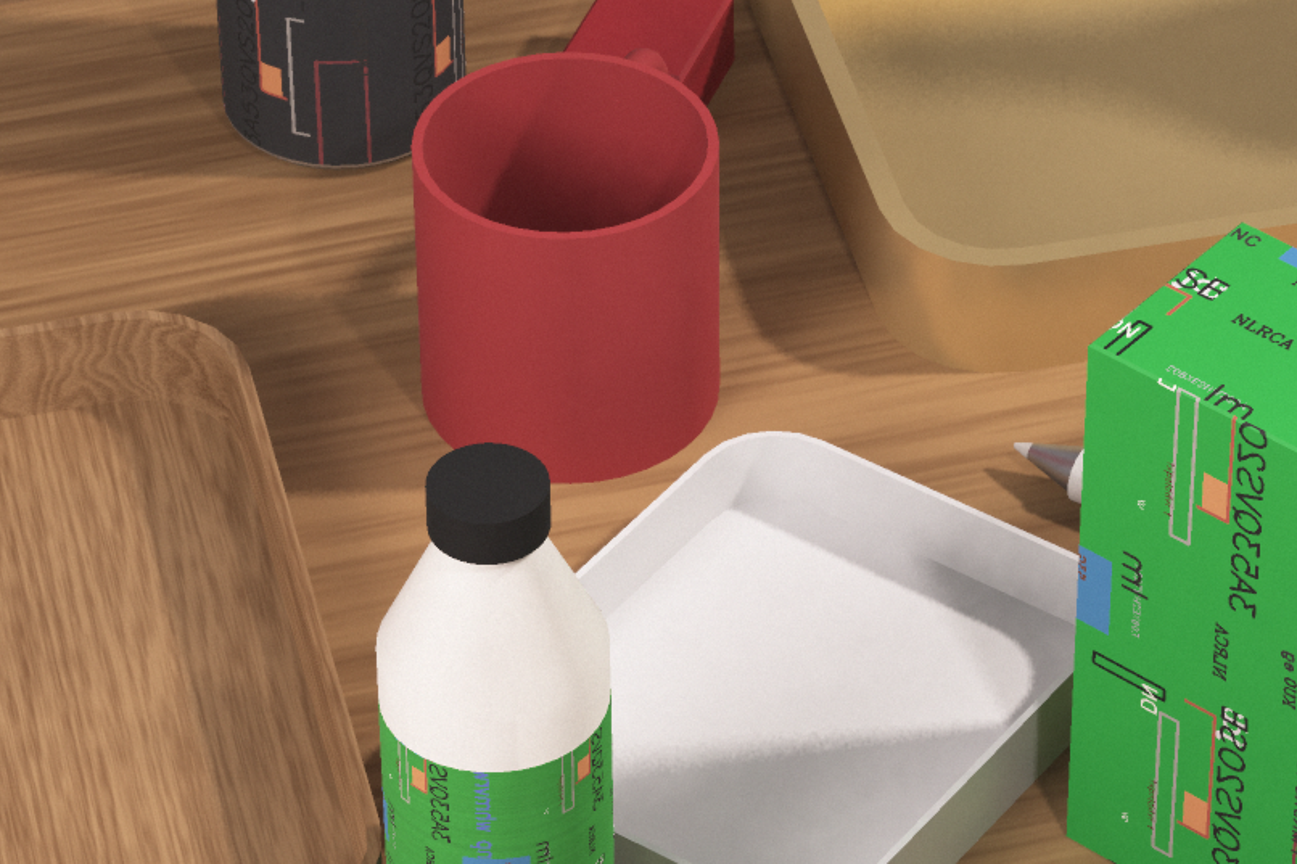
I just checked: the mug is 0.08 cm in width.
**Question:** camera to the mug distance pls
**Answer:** 1.7 meters

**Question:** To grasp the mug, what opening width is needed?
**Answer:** Roughly 0.08 meters. The 0.08 cm figure must have the wrong number or unit.

